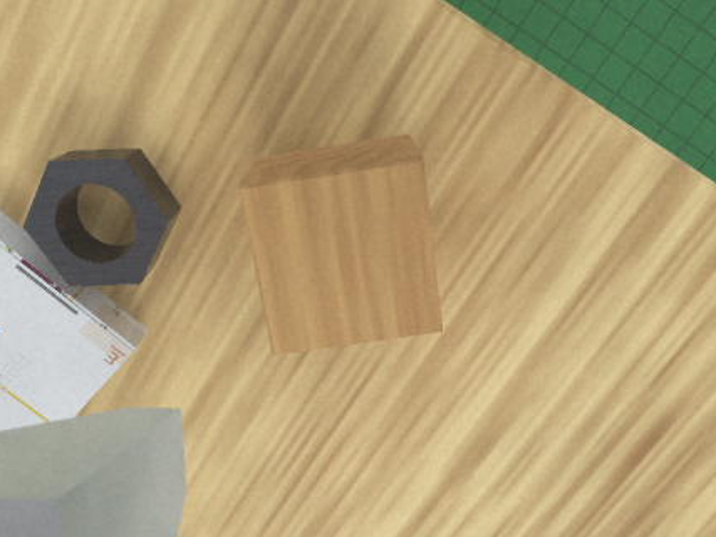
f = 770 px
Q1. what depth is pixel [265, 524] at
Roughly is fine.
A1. 0.29 m

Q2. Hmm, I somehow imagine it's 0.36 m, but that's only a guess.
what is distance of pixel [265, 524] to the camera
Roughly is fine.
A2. 0.29 m

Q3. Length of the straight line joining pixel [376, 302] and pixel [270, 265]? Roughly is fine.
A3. 0.03 m

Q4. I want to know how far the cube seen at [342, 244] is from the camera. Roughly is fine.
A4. 0.21 m

